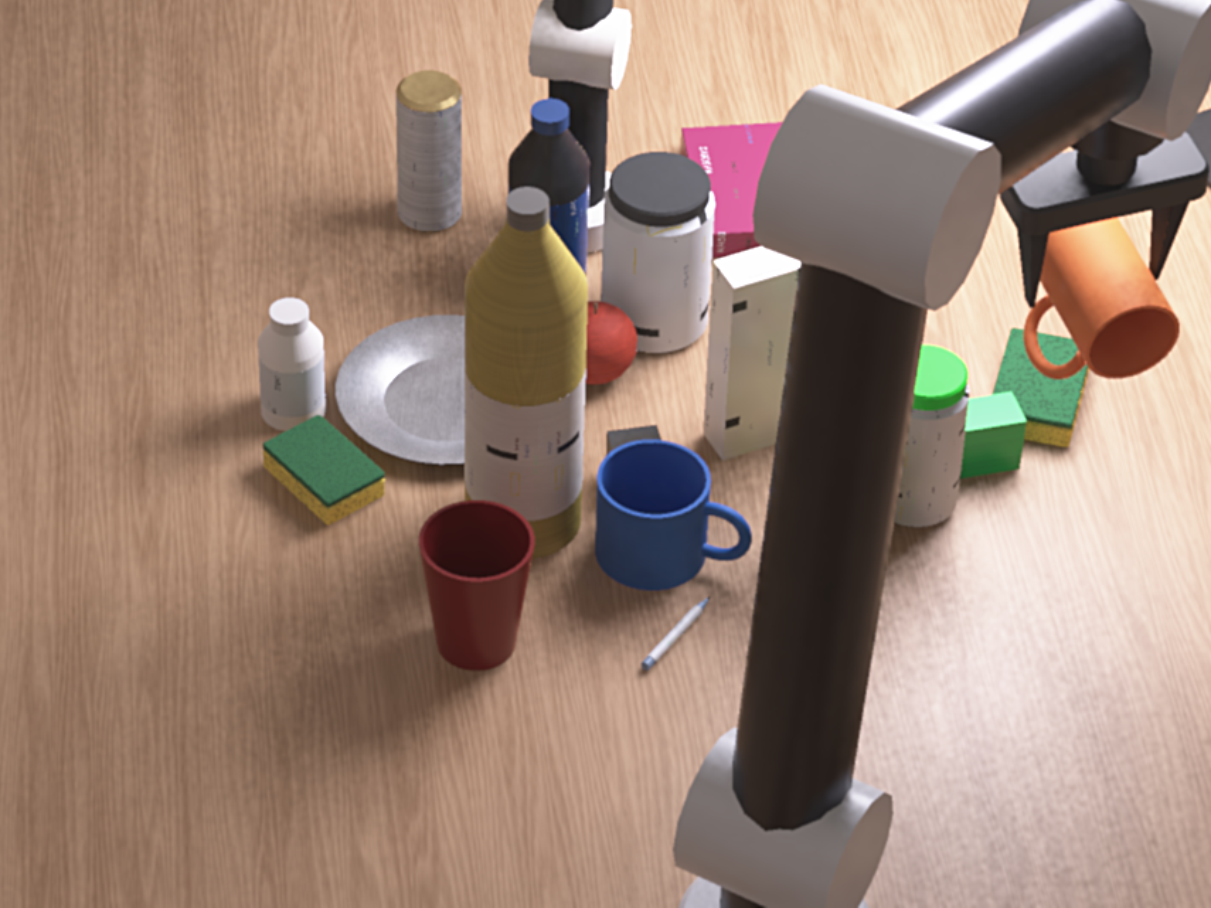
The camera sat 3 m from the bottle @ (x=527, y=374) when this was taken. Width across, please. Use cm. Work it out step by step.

Depth ≈ 300.0 cm (your figure)
Edges: (465, 372), (584, 372)
Size in pixels = 584 − 465 = 119 px
Focal length ≈ 3810 px
Physical size = depth × size in pixels ÷ focal length = 300.0 × 119 ÷ 3810 = 9.4 cm
